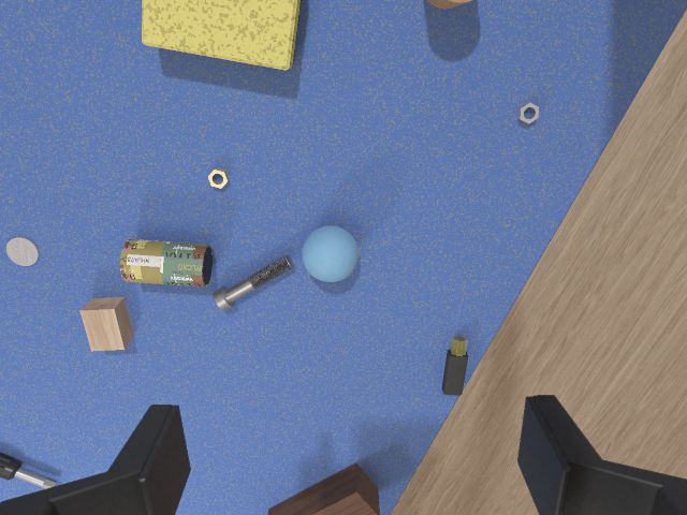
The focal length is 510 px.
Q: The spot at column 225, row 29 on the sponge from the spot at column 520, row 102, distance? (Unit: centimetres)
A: 20.8 cm
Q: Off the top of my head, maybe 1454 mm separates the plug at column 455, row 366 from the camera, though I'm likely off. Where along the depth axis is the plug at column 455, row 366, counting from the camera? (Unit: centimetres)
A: 43.8 cm
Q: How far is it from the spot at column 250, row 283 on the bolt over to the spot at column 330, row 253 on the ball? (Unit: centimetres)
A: 7.8 cm
